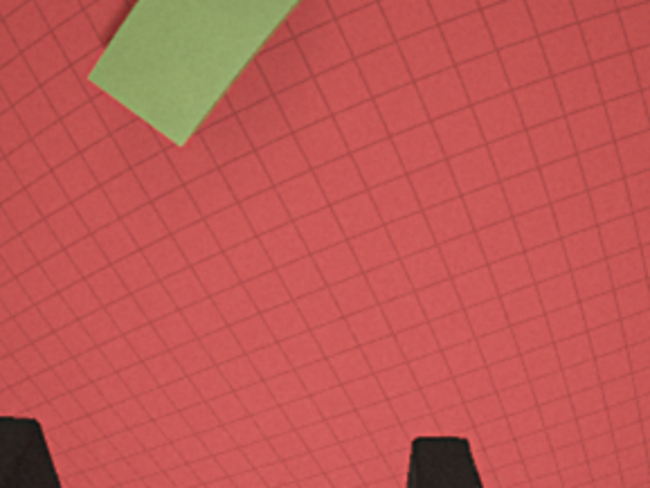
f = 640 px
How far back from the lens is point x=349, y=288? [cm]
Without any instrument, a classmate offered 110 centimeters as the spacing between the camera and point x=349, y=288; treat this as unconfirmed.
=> About 35.5 cm
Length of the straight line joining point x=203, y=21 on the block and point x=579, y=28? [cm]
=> About 17.4 cm
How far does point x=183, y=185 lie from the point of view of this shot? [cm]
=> About 33.6 cm
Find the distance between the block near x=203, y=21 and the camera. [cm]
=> About 26.5 cm
